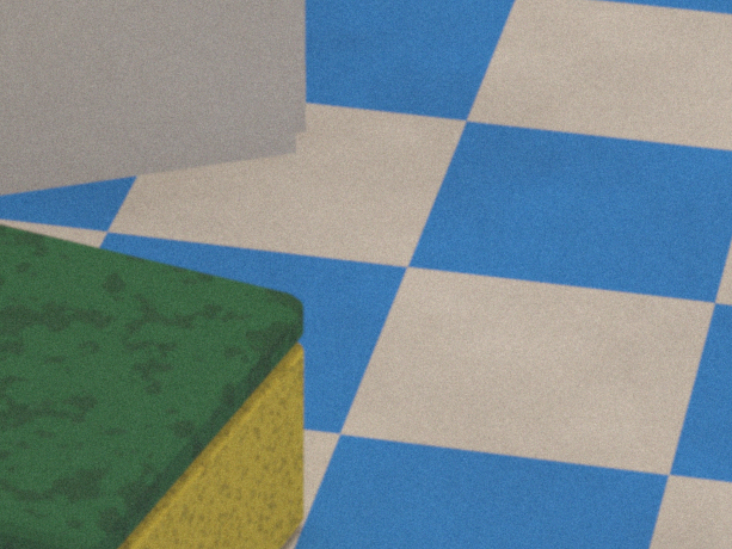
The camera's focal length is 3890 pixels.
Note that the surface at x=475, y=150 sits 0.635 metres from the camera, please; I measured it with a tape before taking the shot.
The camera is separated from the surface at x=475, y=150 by 0.635 metres.
